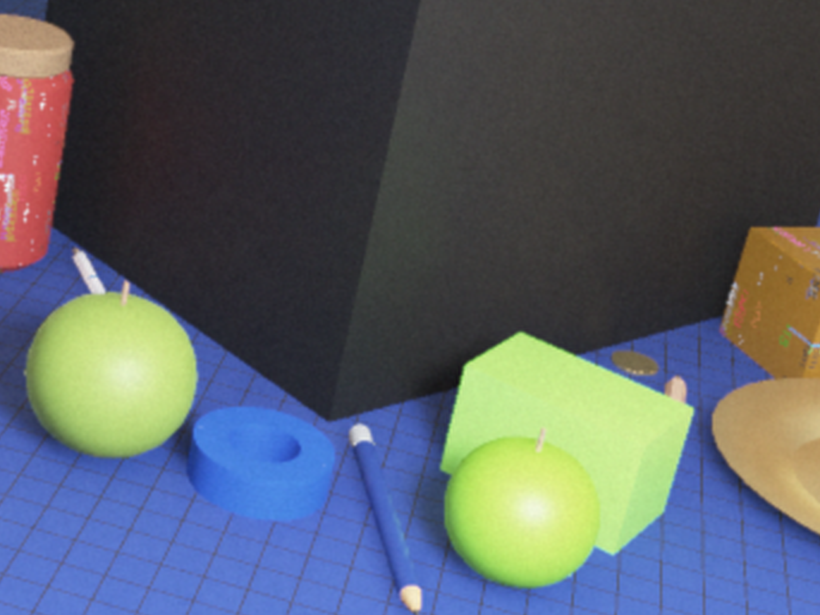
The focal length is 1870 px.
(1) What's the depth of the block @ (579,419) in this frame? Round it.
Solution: 80 cm
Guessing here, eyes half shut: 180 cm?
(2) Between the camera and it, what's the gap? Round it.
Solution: 80 cm
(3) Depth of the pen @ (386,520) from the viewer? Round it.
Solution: 78 cm
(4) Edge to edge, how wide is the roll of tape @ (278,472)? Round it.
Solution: 6 cm
